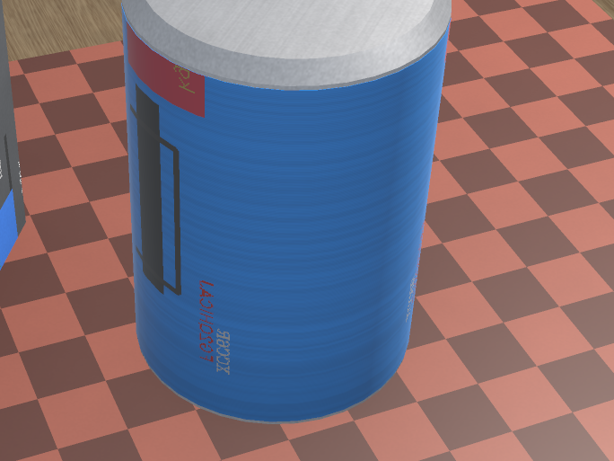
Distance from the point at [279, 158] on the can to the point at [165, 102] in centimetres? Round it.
Just about 3 cm.

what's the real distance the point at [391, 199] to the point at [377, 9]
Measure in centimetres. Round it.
They're about 4 cm apart.

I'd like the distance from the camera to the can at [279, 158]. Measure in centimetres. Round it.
Estimated at 30 cm.

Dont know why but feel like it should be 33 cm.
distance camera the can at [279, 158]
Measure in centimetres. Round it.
Looks like 30 cm.

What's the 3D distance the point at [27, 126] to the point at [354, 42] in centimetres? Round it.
About 19 cm, straight-line.

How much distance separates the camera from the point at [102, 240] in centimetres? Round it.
Roughly 41 cm from the viewpoint.

